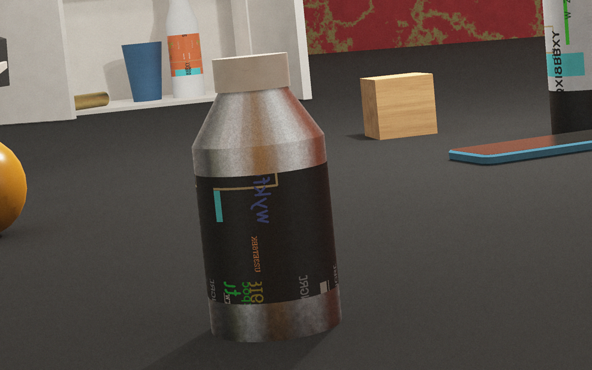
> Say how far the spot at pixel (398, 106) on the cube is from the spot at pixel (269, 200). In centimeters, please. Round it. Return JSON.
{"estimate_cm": 74}
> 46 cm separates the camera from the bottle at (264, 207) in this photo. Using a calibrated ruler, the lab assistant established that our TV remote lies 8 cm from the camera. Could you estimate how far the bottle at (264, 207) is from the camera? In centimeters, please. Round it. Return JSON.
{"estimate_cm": 46}
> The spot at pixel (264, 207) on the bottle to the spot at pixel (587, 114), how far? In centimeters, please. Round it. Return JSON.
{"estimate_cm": 64}
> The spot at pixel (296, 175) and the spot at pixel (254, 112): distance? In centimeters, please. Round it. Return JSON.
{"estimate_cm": 3}
